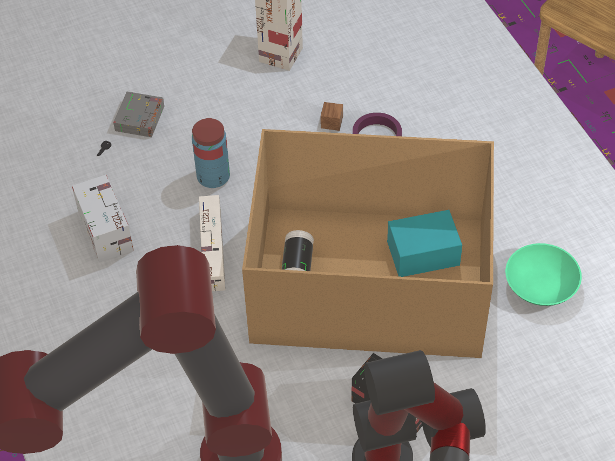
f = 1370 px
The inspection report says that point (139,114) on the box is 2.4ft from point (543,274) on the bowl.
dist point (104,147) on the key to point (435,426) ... 2.8ft
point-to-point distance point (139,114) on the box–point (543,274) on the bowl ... 2.4ft
